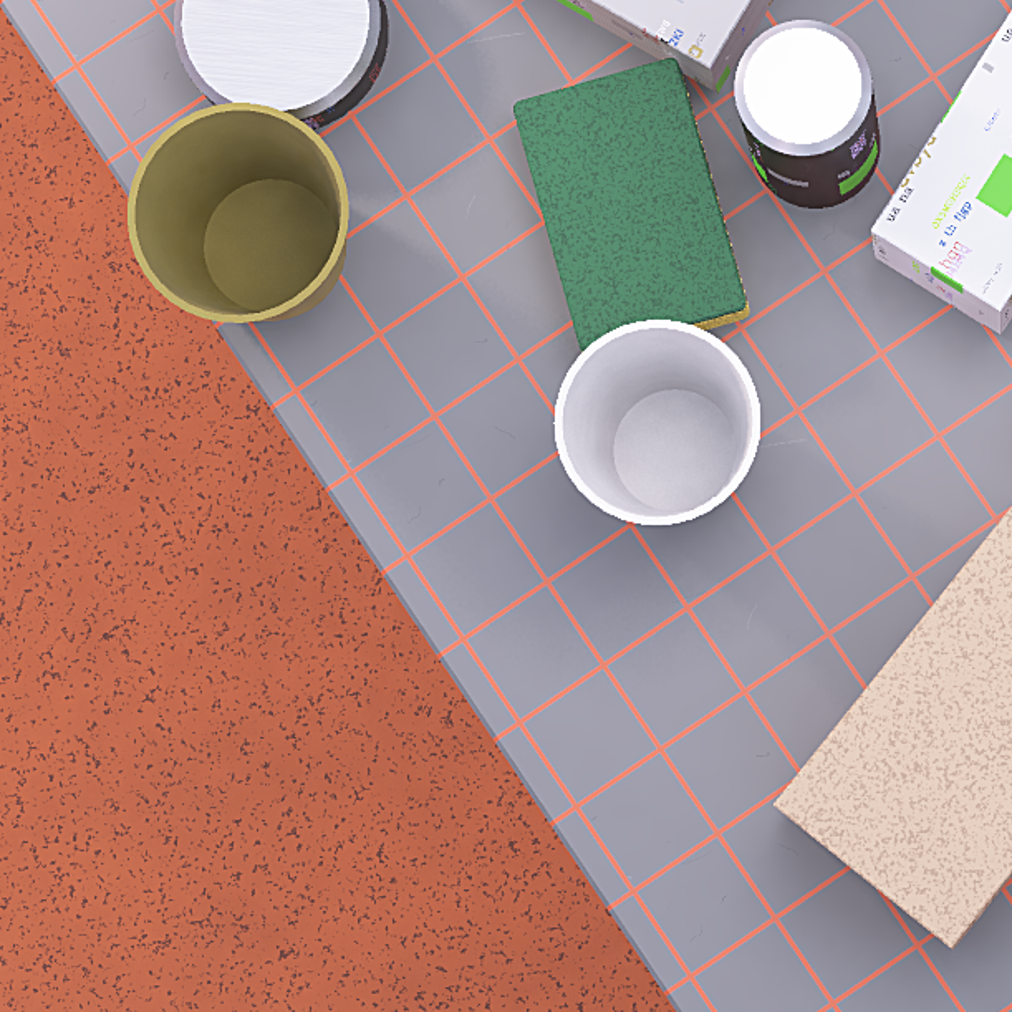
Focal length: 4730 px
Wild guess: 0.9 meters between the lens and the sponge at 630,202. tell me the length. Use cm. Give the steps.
Distance from the camera: about 191.6 cm
Endpoints: (594, 80), (661, 319)
Size in pixels = sqrt((661 - 594)^2 + (319 - 80)^2) = 248 px
Actual size = distance from the camera * size in pixels / focal length = 191.6 * 248 / 4730 = 10.0 cm
